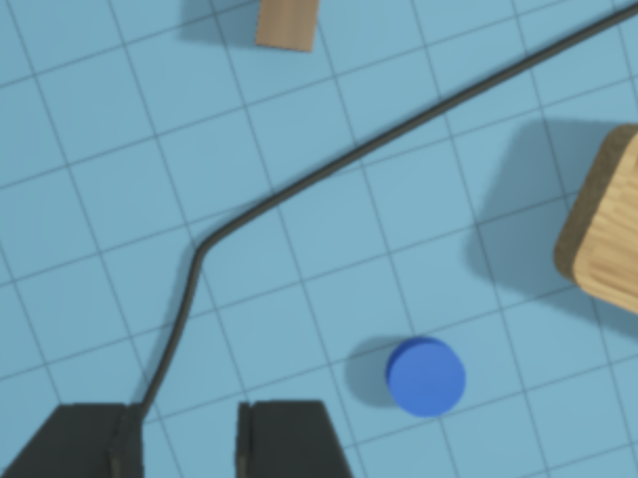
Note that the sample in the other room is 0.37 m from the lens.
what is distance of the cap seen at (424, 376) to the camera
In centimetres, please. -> The depth is 36.7 cm.
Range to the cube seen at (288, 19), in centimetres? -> 33.6 cm or so.
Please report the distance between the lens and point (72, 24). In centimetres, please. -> The depth is 34.9 cm.
